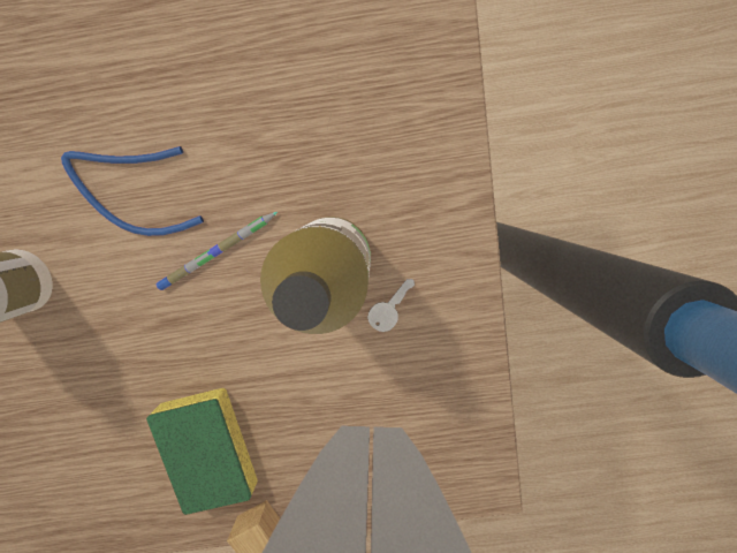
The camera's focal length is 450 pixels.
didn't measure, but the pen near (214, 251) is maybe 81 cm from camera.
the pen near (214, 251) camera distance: 41 cm
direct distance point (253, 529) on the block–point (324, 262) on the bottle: 31 cm
